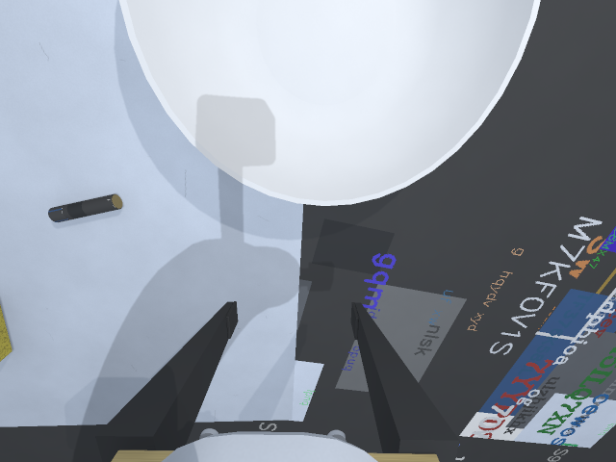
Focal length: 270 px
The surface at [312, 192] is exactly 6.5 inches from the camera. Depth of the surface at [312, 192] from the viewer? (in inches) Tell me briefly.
6.5 inches from the camera.
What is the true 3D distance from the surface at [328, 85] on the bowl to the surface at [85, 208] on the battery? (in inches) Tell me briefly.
Straight line: 7.2 inches.
